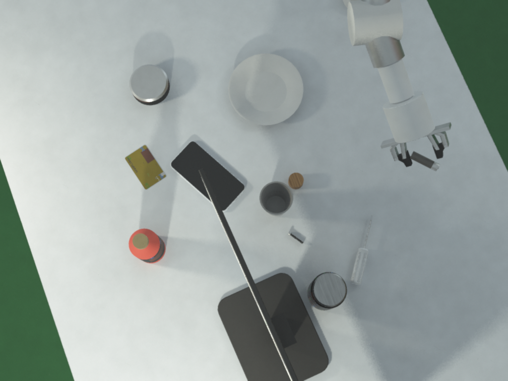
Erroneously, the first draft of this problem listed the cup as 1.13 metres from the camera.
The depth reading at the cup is 1.57 metres.
